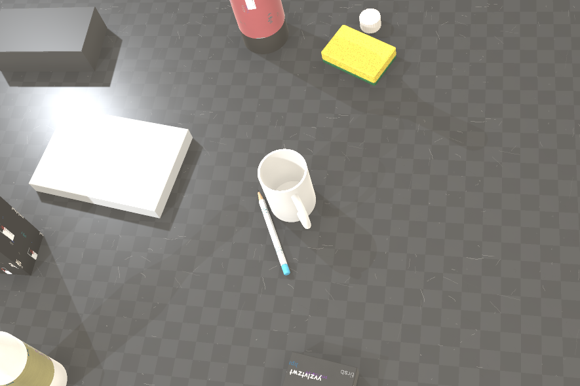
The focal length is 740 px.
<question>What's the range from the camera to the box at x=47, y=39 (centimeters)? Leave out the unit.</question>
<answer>121.5</answer>
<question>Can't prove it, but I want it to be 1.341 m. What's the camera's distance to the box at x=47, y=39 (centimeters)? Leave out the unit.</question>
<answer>121.5</answer>
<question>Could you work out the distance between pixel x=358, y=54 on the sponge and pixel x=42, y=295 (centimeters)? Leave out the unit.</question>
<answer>59.1</answer>
